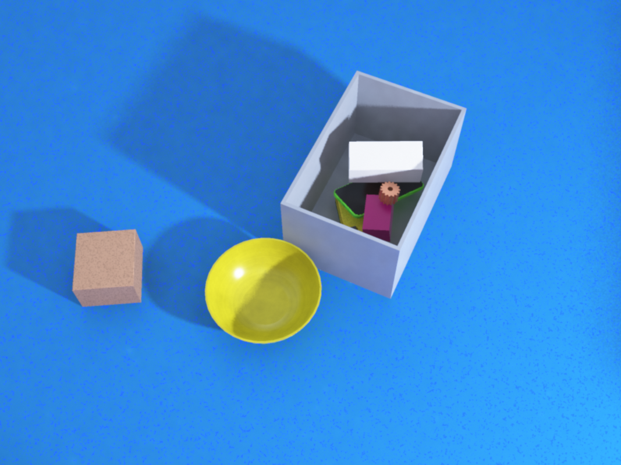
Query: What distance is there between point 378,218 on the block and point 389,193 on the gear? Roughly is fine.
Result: 5 cm.
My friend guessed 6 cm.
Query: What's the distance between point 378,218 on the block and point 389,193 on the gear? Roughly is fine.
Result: 5 cm.
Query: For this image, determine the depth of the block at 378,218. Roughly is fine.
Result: 126 cm.
